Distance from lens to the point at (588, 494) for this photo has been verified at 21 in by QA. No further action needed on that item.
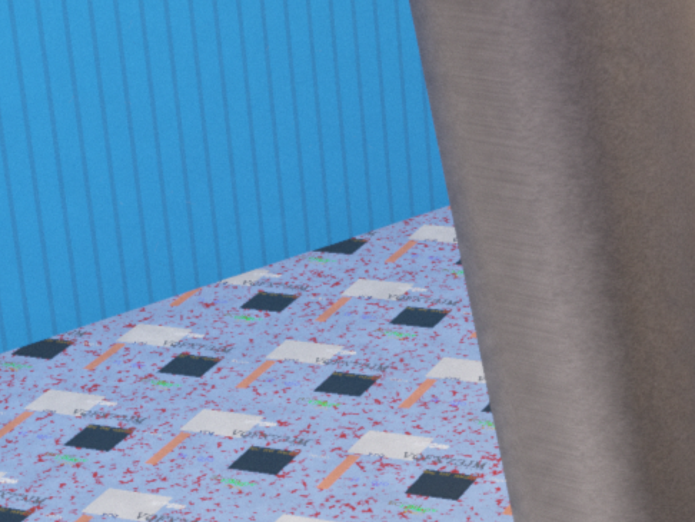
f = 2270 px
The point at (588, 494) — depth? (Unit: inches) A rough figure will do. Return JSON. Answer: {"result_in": 21}
